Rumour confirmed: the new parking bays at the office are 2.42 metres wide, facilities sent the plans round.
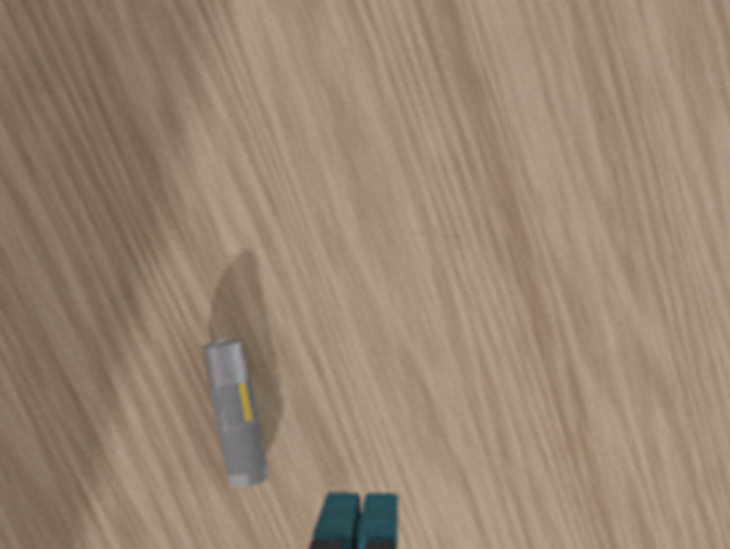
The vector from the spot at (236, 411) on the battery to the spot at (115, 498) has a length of 0.052 metres.
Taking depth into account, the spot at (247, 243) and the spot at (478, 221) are 0.089 metres apart.
